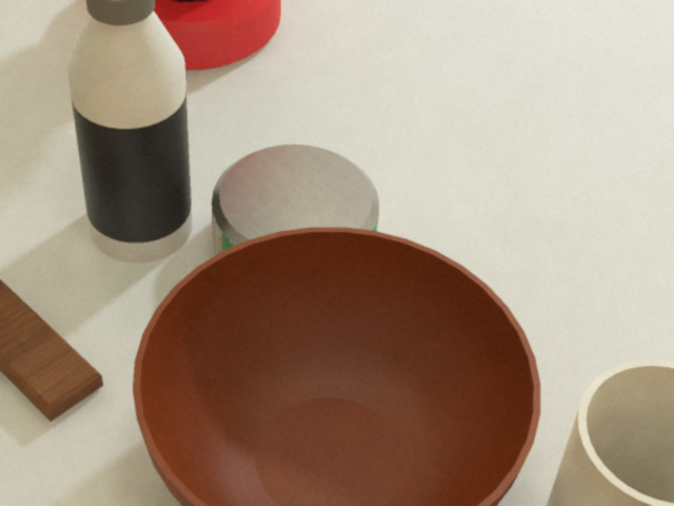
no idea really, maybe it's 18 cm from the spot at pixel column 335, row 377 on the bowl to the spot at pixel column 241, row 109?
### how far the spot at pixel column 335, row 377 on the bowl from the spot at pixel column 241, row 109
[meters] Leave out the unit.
0.205

